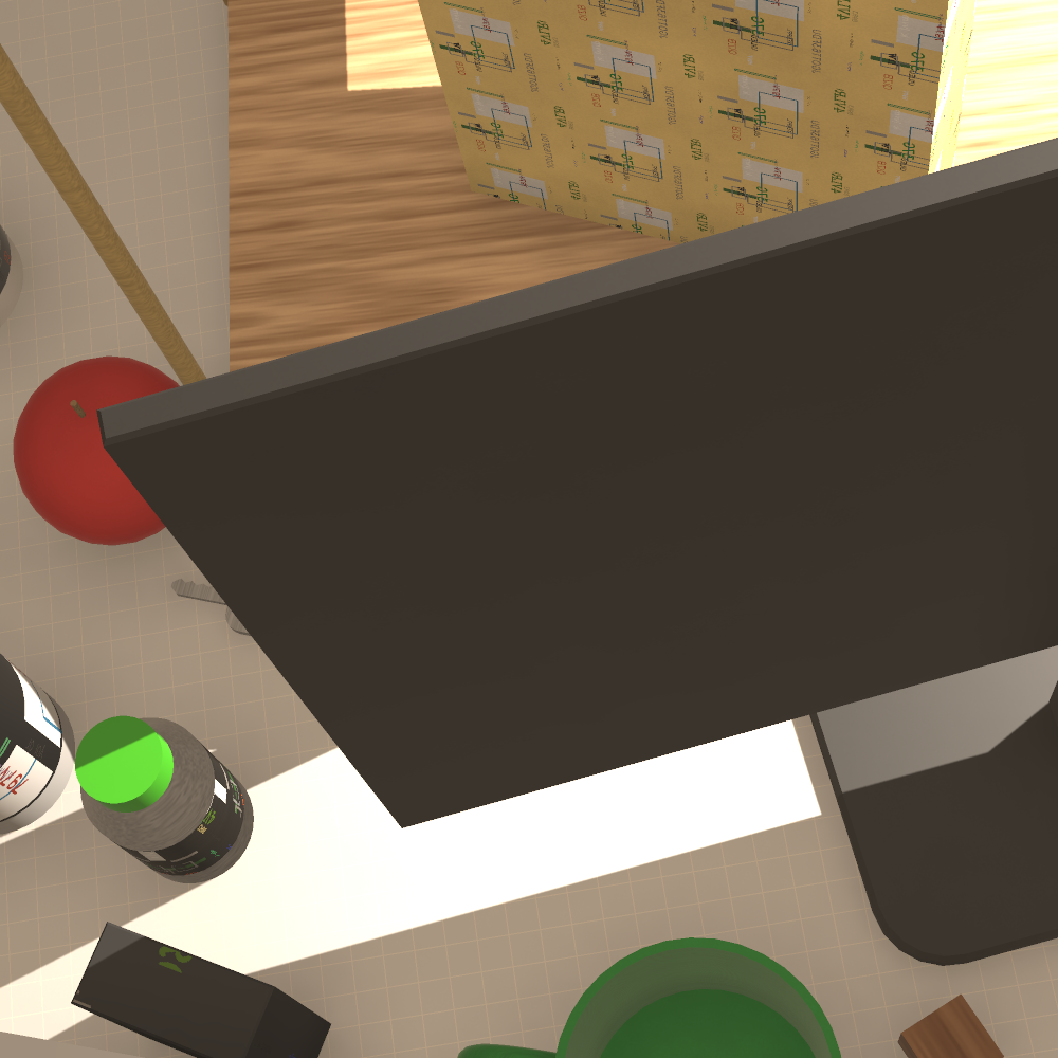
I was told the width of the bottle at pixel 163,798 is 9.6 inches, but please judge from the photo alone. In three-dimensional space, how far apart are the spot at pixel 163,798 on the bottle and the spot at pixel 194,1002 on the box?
The distance is about 2.8 inches.
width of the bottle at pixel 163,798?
1.7 inches
